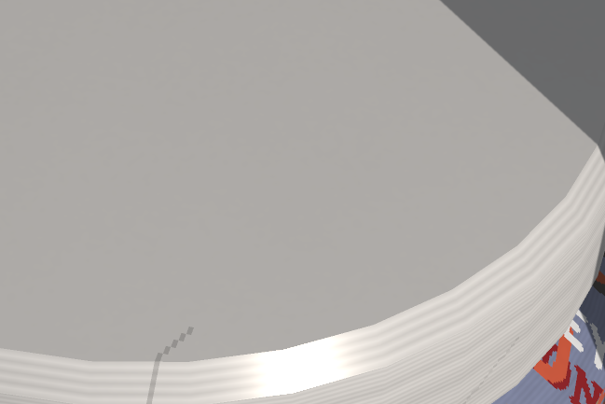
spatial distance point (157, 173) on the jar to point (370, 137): 0.6 inches.
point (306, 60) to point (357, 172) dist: 0.5 inches.
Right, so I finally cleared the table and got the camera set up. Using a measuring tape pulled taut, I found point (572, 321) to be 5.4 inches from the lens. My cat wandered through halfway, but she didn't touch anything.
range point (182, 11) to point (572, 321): 1.5 inches.
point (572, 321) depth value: 5.4 inches.
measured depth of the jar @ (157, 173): 4.9 inches.
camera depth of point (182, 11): 5.4 inches.
